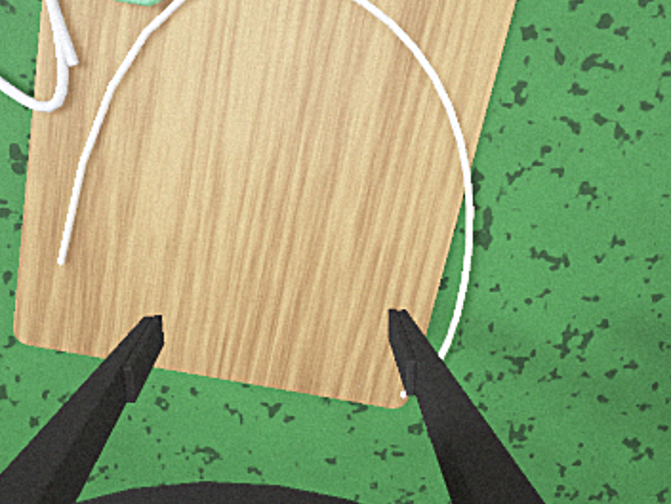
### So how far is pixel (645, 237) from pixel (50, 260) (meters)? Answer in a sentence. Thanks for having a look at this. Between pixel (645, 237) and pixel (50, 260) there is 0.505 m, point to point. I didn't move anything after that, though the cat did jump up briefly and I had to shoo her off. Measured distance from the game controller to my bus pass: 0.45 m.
The stated value is 0.505 m.

